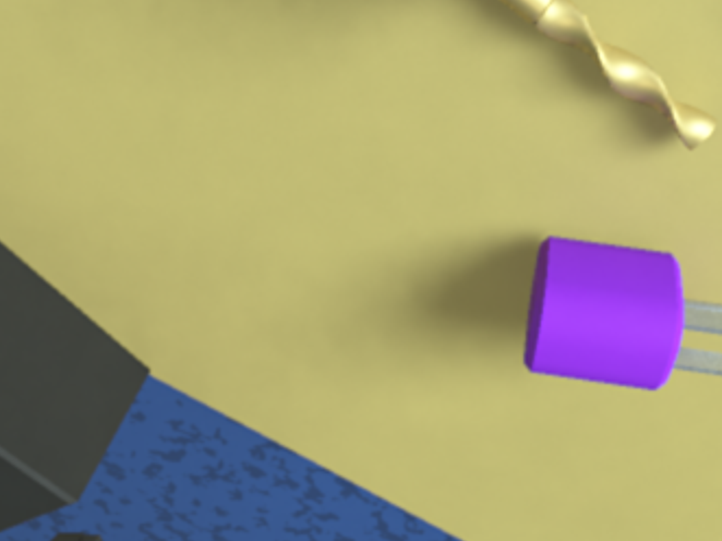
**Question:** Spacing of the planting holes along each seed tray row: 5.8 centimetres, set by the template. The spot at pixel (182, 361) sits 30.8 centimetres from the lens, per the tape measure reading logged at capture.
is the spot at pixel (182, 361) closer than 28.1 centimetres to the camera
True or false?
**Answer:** False

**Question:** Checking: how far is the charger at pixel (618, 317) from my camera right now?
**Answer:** 20.8 centimetres.

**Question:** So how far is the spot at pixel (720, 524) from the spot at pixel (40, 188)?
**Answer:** I get 26.8 centimetres.

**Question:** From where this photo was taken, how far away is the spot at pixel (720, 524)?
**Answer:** The depth is 30.4 centimetres.

